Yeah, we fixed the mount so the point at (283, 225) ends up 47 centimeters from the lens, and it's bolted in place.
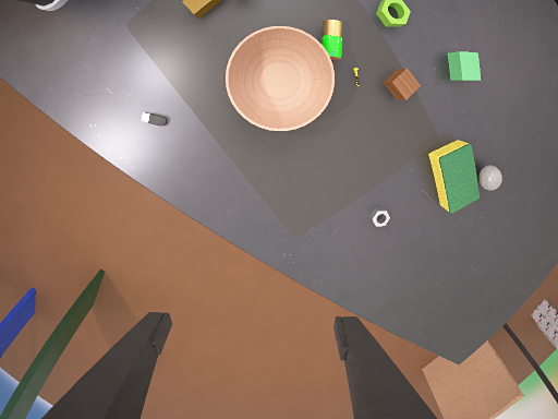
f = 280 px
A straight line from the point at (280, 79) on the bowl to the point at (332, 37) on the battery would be 9.7 centimeters long.
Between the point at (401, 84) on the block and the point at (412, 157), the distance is 13 centimeters.
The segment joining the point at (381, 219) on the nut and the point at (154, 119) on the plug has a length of 41 centimeters.
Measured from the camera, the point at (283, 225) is 47 centimeters away.
